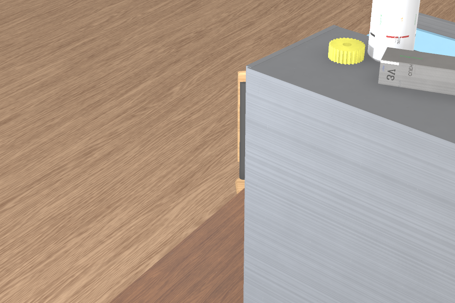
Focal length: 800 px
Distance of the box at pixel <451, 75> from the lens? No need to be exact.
106 centimetres
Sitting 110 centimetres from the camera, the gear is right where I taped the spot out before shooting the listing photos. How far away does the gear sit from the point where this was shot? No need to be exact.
110 centimetres
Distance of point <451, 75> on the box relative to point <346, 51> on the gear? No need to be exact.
16 centimetres
